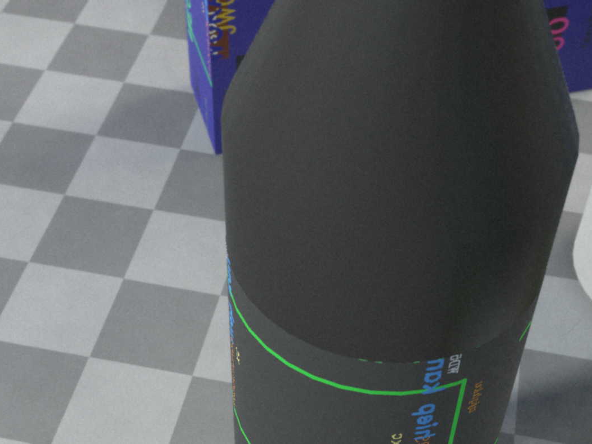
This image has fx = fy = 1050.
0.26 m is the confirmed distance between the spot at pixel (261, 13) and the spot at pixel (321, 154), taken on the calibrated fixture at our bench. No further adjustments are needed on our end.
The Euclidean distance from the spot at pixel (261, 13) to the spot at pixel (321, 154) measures 0.26 m.
